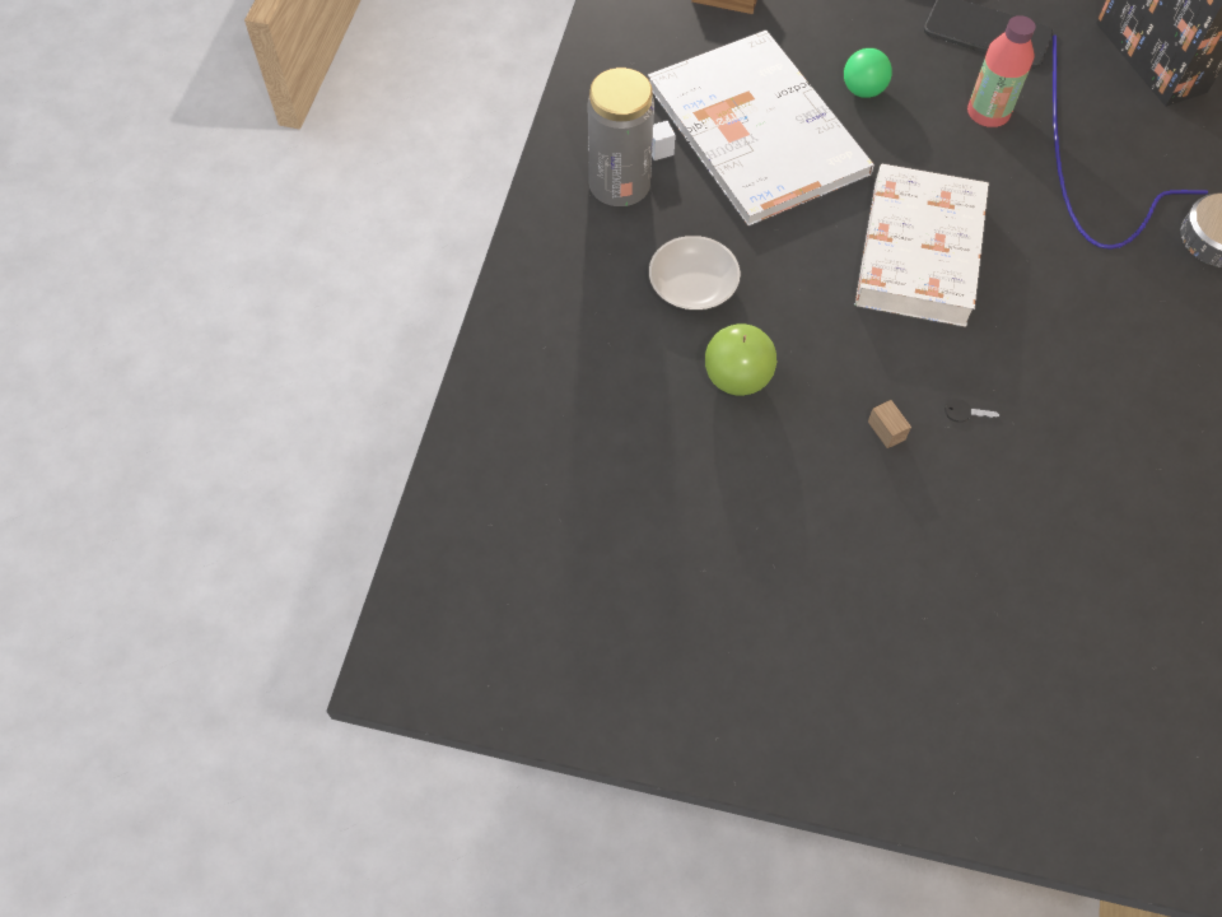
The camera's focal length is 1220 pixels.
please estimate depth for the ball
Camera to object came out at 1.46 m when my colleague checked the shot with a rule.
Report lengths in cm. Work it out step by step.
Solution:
Distance = 146.0 cm, as given
No estimate is needed, so the answer is 146.0 cm.
